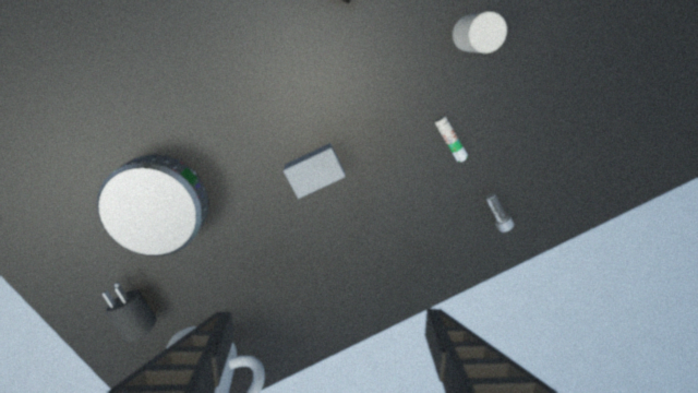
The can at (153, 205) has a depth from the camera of 36 centimeters.
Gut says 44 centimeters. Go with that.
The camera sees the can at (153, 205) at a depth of 36 centimeters.
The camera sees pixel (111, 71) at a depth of 35 centimeters.
